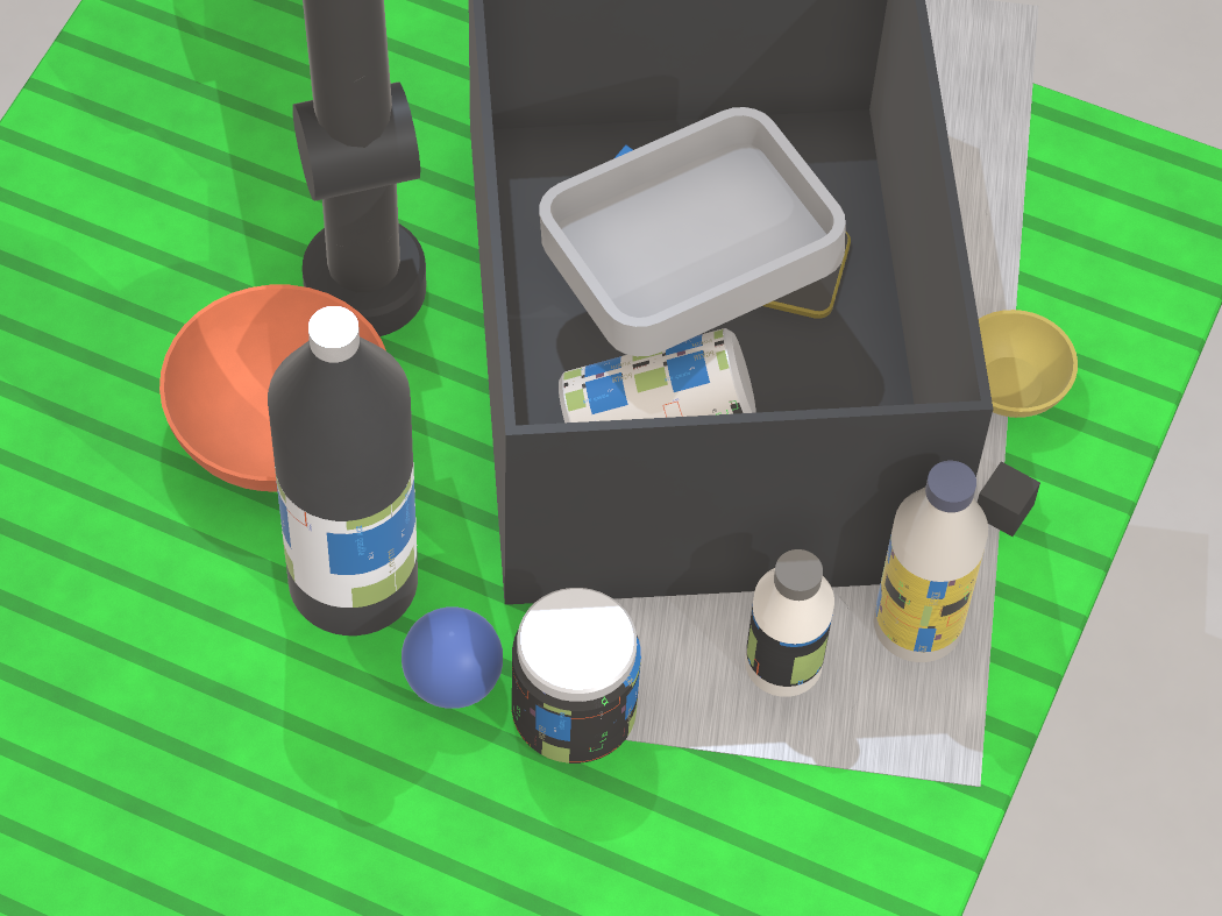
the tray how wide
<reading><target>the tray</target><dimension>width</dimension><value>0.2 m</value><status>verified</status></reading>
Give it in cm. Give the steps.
True size ≈ 20.0 cm (your figure)
So the width is 20.0 cm.
